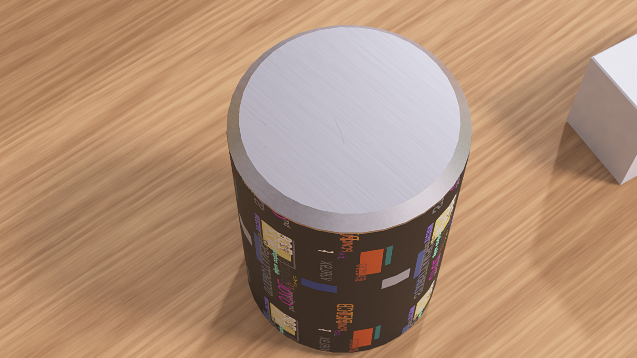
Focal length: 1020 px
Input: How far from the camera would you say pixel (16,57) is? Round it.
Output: About 18 inches from the camera.
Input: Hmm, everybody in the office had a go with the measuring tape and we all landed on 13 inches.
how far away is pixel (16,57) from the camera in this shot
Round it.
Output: That's 13 inches.
